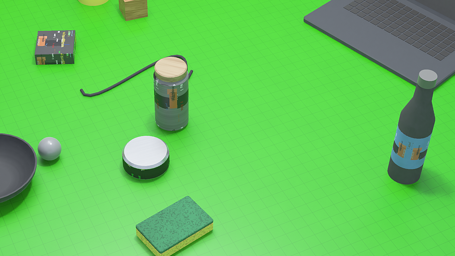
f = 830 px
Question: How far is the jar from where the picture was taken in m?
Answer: 1.52 metres

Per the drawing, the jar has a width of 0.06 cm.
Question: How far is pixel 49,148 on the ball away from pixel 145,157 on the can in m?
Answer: 0.17 metres

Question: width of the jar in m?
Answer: About 0.06 metres, going by the photo. Is 0.06 cm a typo?

